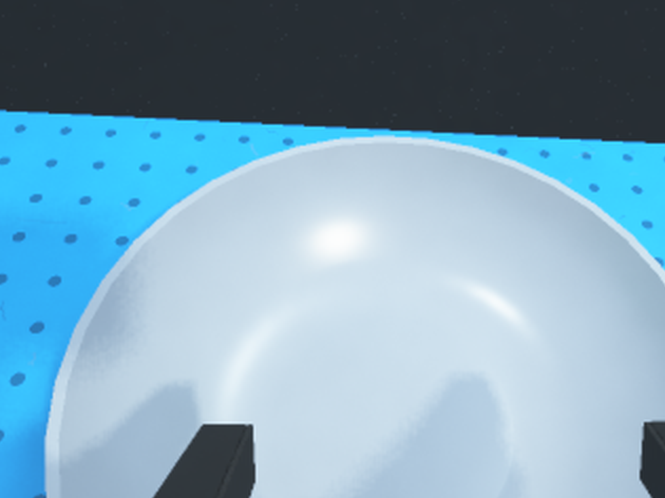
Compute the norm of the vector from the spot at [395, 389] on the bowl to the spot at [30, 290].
0.128m
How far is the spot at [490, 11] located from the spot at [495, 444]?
1.756m
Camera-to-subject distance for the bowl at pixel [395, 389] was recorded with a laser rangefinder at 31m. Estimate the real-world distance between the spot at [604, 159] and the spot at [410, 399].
0.14m
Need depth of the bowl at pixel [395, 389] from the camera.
It looks closer to 0.212m, so I'd double-check that 31m.
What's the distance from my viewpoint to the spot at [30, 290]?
0.24m
